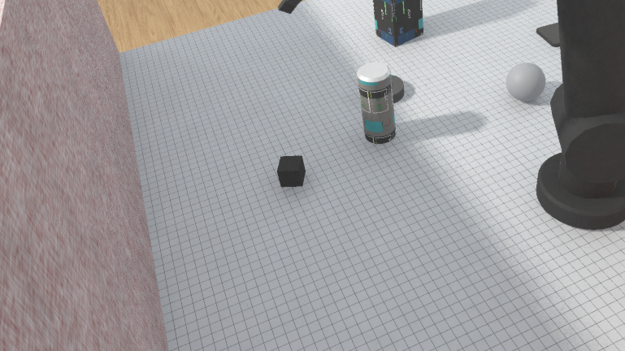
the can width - 0.05 meters.
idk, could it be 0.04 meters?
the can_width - 0.05 meters.
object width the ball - 0.07 meters.
